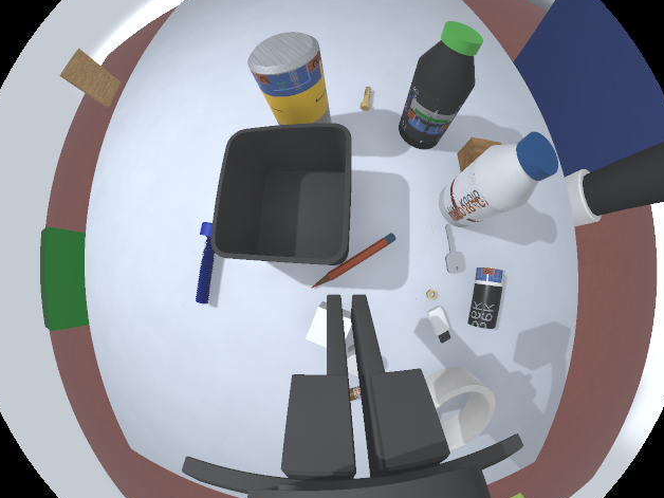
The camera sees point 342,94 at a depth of 24.9 cm.
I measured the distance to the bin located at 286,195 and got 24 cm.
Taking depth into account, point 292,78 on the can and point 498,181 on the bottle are 15.7 cm apart.
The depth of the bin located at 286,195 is 24 cm.
